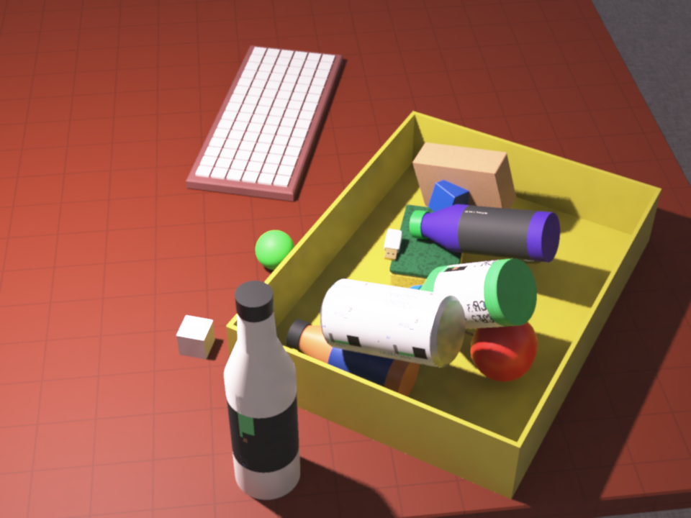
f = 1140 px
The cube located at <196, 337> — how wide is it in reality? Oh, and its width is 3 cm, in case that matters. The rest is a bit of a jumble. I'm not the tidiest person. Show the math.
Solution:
Actual size = 3.0 cm (given)
There's nothing to calculate: the width is 3.0 cm.
